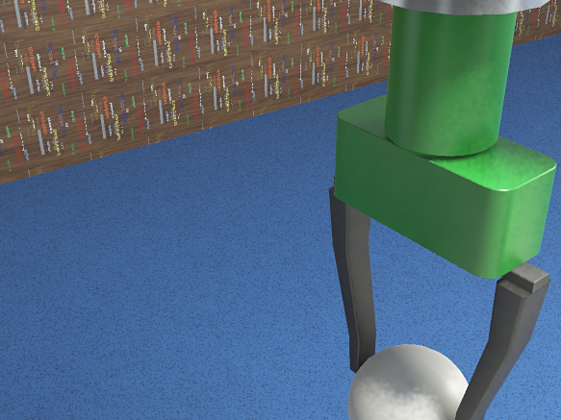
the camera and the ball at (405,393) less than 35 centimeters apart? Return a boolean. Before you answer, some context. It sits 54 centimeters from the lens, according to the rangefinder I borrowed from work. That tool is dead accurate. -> false
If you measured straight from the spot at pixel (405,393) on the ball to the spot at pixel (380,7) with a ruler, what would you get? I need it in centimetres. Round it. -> 444 centimeters
